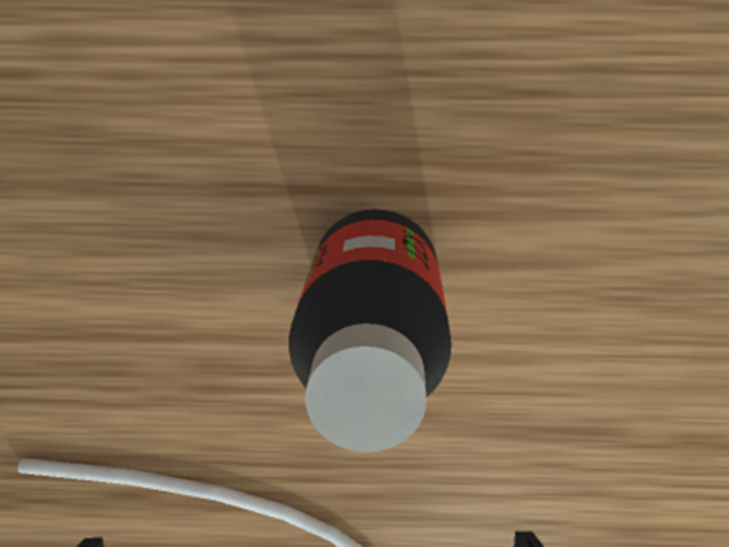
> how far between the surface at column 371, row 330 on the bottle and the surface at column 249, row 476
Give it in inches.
5.9 inches
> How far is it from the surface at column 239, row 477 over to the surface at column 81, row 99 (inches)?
6.5 inches
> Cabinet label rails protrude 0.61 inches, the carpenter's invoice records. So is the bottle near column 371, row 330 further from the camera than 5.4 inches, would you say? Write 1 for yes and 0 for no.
1
